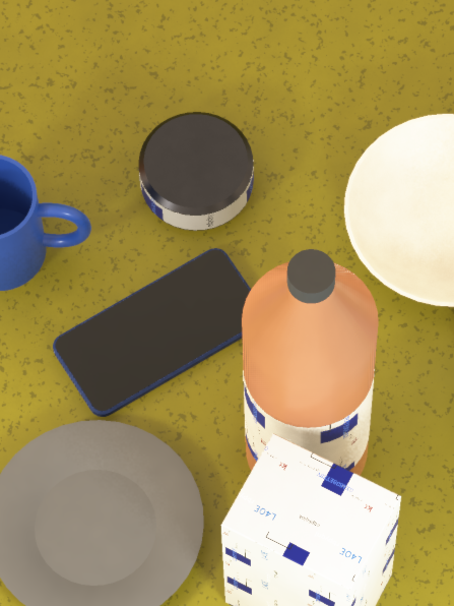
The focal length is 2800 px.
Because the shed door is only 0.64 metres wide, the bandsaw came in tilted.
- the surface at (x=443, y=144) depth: 2.09 metres
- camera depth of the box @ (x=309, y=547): 1.81 metres
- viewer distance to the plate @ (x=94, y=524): 1.99 metres
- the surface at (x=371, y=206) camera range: 2.07 metres
